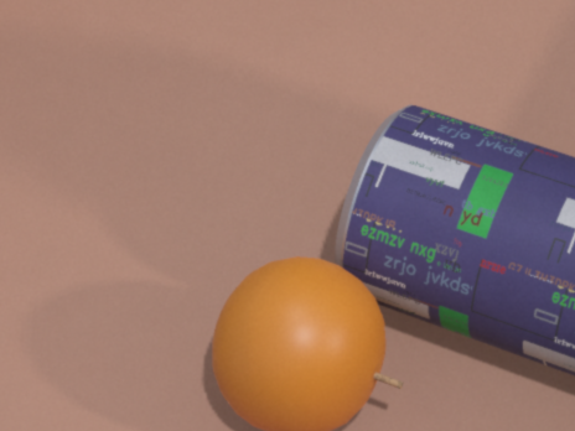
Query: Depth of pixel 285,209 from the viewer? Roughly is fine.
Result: approximately 73 cm
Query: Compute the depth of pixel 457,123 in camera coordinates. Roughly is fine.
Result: approximately 66 cm
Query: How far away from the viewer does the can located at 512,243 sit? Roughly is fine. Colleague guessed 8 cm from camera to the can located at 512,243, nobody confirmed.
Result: approximately 62 cm
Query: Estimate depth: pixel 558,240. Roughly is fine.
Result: approximately 62 cm
